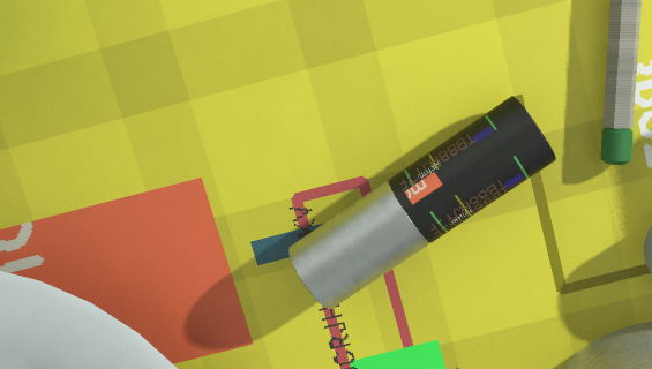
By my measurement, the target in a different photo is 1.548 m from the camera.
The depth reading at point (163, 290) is 0.217 m.
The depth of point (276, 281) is 0.214 m.
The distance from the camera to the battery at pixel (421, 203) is 0.189 m.
